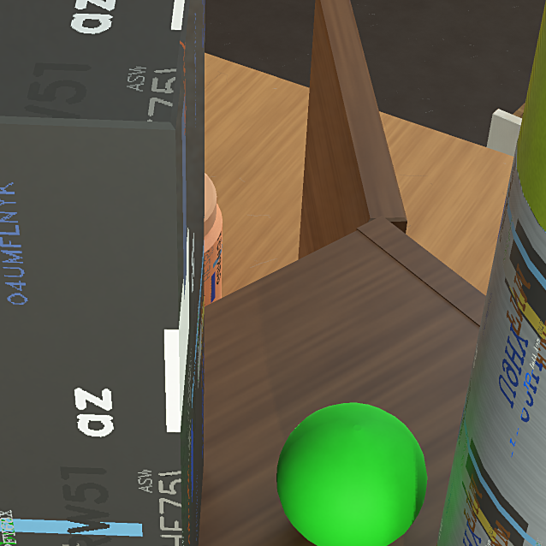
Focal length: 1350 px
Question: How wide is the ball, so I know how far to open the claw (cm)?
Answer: 3.9

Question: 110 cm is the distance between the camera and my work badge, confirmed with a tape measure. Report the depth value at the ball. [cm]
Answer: 33.8

